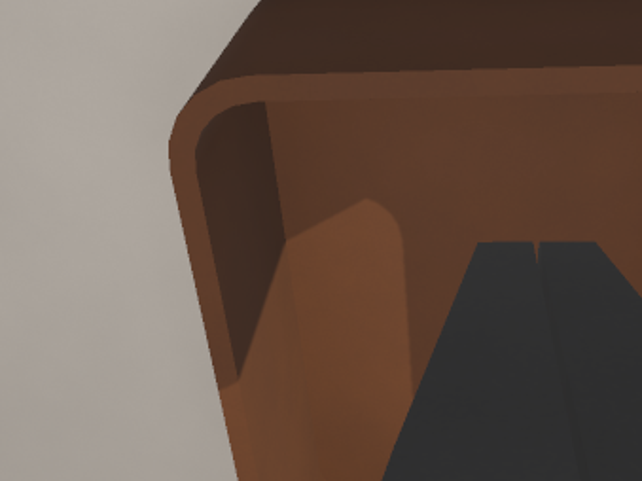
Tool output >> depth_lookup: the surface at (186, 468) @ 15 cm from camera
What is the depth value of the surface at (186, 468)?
15 cm

